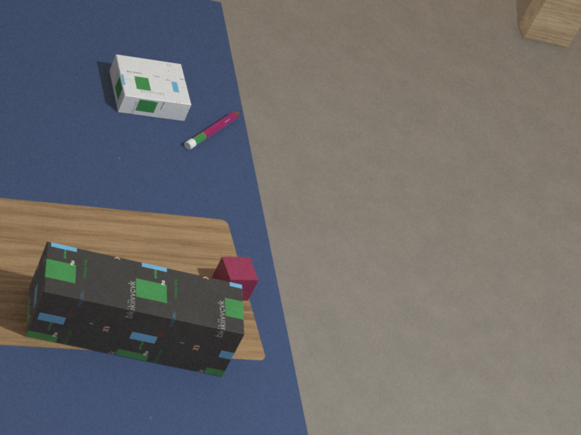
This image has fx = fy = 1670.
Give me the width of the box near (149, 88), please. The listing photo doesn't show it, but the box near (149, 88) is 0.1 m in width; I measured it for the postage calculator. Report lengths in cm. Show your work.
Real size = 10.0 cm (from the question)
Answer: 10.0 cm
